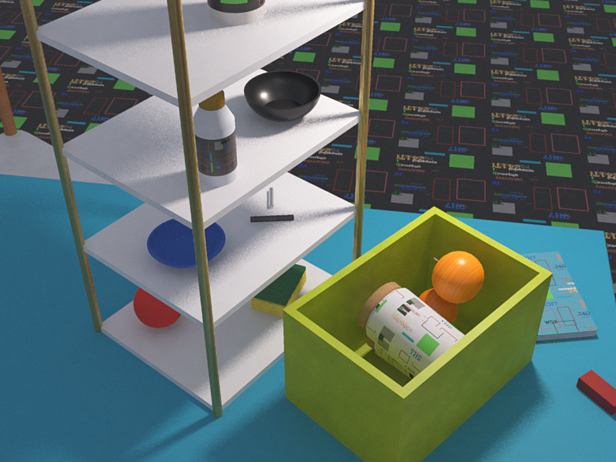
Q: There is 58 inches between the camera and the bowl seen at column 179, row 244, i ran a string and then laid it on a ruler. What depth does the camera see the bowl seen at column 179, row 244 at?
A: 58 inches, as you mentioned.
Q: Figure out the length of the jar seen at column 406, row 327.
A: 5.9 inches end to end.
